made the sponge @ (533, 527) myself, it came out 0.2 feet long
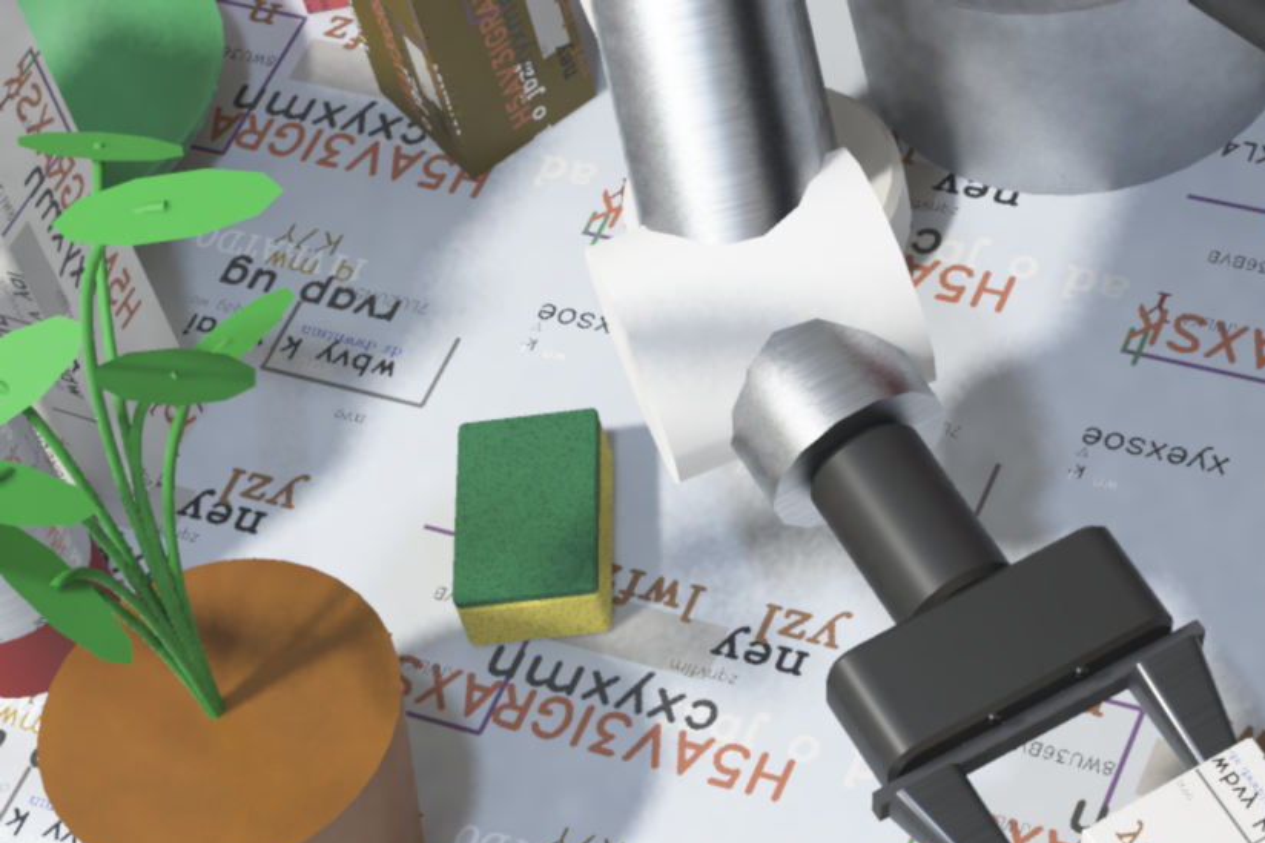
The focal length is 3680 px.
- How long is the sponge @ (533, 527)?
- 0.2 feet.
